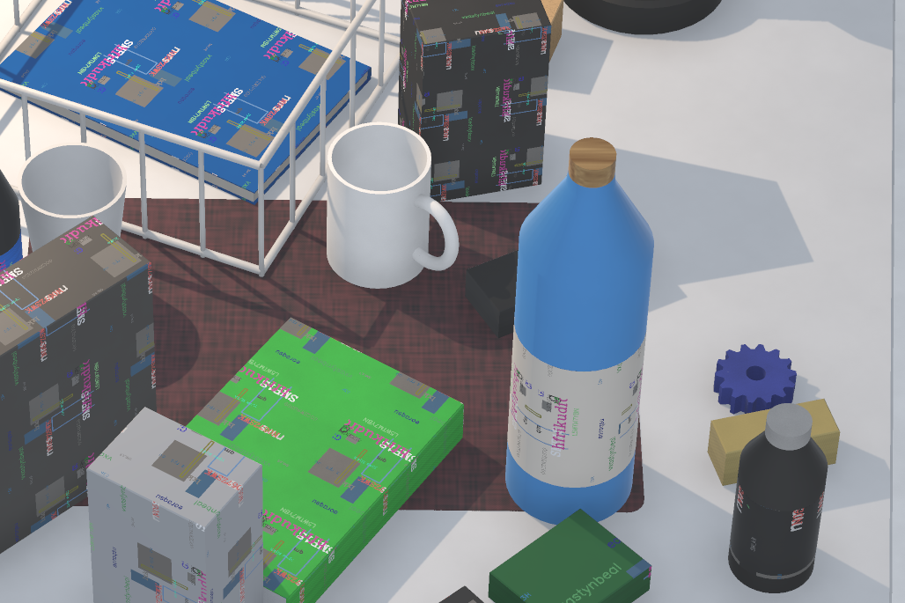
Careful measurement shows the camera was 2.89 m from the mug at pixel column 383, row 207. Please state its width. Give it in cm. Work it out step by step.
Depth = 289.0 cm, as given
Opposite edges: (326, 222), (430, 187)
Size in the image = sqrt((430 - 326)^2 + (222 - 187)^2) = 110 px
Focal length ≈ 4040 px
True size = depth * size in the image / focal length = 289.0 * 110 / 4040 = 7.9 cm
